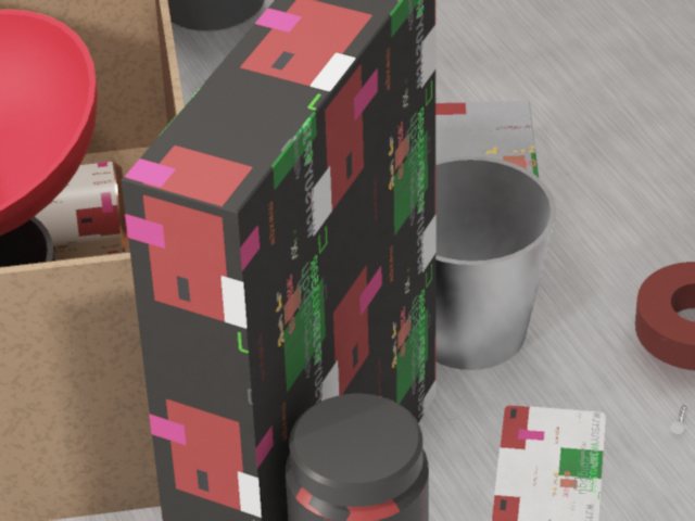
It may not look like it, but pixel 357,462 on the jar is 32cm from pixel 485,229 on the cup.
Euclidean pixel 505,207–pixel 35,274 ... 32.6cm
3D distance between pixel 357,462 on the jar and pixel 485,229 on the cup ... 32cm
